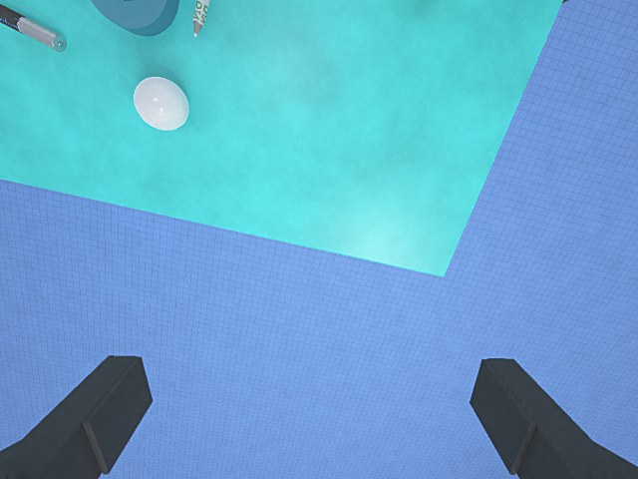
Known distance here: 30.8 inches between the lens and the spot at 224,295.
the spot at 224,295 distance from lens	30.8 inches
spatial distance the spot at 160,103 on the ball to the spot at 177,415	42.7 inches
